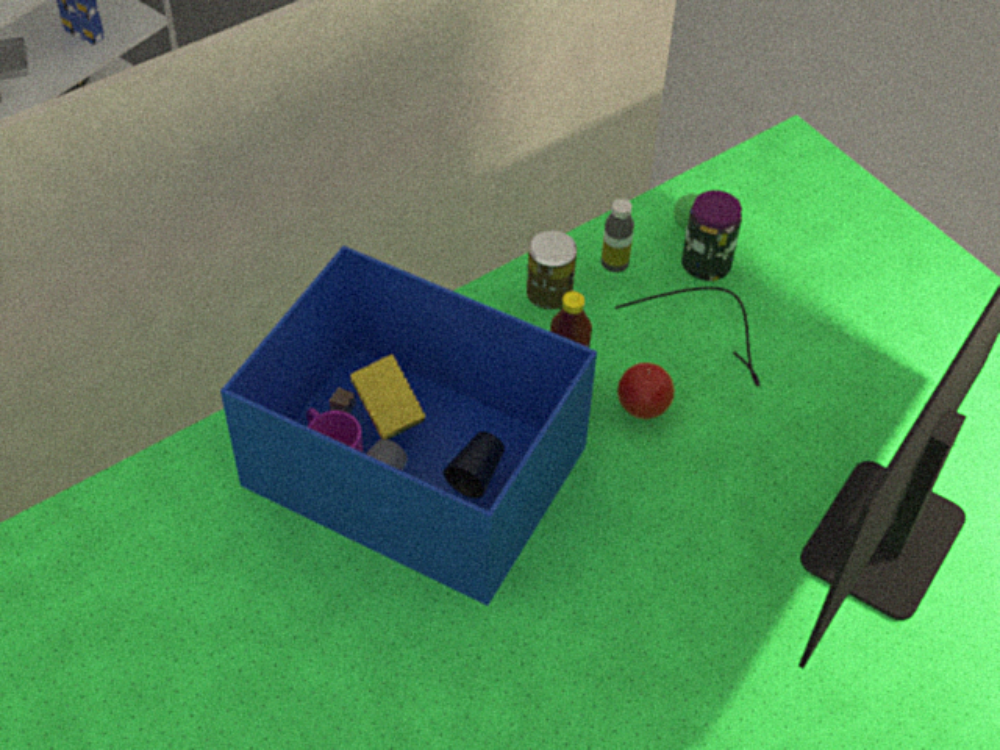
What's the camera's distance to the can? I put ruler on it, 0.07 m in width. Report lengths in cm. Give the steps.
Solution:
True size = 7.0 cm (given)
Edge pixels: (529, 269), (574, 271)
Apparent size = √((574 - 529)² + (271 - 269)²) = 45 px
Focal length ≈ 1420 px
Distance from the camera = focal length × true size / apparent size = 1420 × 7.0 / 45 = 220.9 cm
